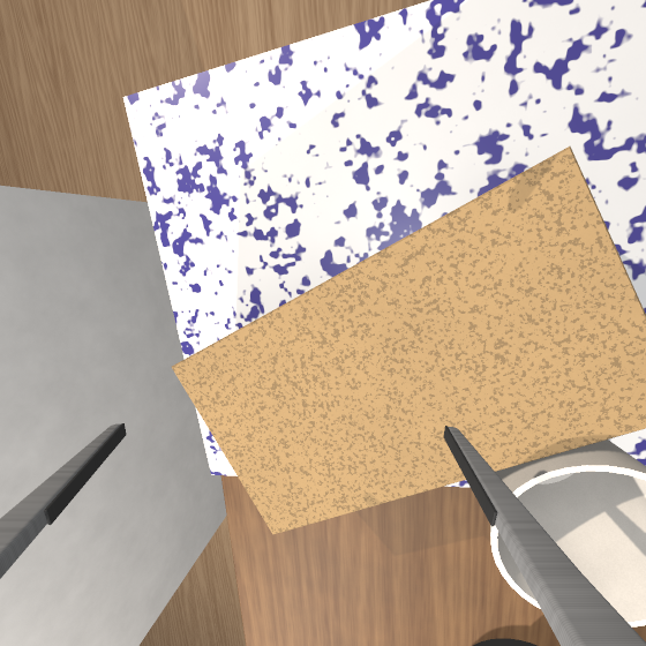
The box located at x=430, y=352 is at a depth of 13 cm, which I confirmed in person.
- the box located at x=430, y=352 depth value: 13 cm
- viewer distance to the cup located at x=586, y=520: 16.5 cm
